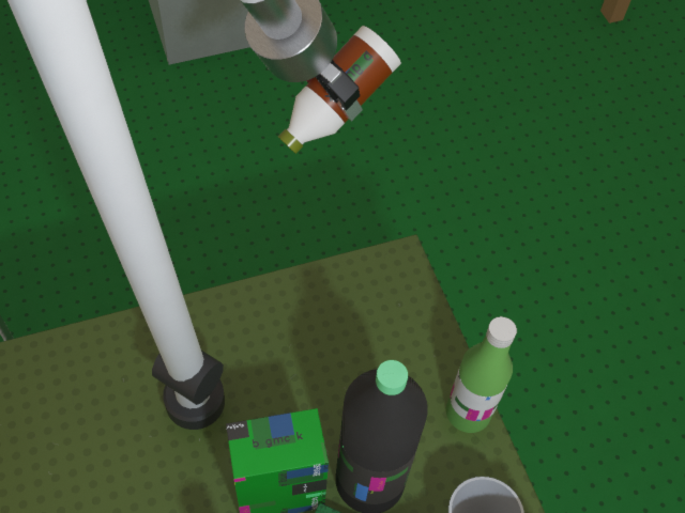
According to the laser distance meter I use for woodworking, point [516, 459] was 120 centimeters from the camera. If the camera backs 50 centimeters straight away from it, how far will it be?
That would be 170 centimeters.
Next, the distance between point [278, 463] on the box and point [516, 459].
It comes to 36.5 centimeters.
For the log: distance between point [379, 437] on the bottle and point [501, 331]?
19.9 centimeters
